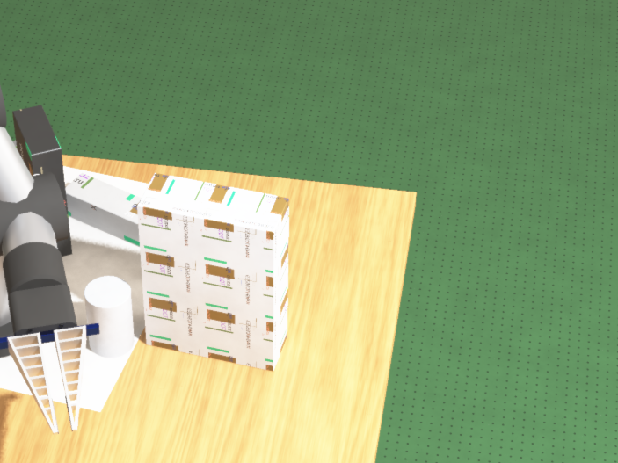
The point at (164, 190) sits 6.5 ft from the camera.
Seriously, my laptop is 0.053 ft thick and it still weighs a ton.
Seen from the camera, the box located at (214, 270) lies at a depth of 6.5 ft.
